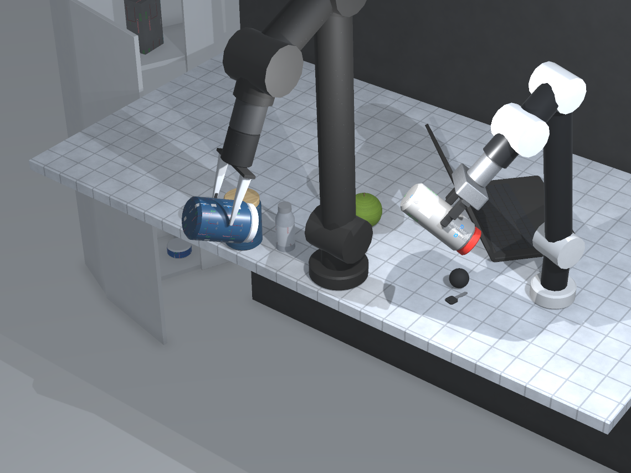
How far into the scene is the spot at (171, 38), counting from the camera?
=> Somewhere near 4.04 m.
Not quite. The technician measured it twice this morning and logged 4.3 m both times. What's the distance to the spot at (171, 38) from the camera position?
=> It's 4.3 m away.
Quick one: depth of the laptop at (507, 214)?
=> Depth: 3.13 m.
